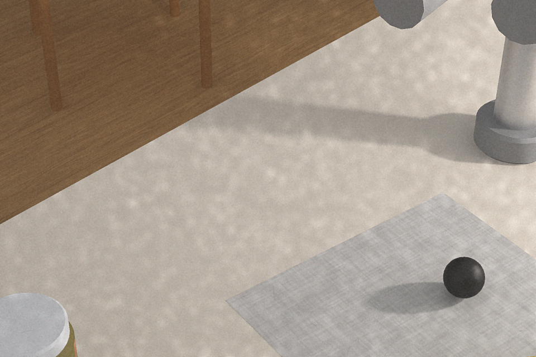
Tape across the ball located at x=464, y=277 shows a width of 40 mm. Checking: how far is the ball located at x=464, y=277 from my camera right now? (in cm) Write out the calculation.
Physical span ≈ 4.0 cm (your figure)
Opposite edges: (443, 277), (484, 277)
Apparent span = 484 - 443 = 41 px
Focal length ≈ 1110 px
Distance from the camera = focal length × physical span / apparent span = 1110 × 4.0 / 41 = 108.3 cm
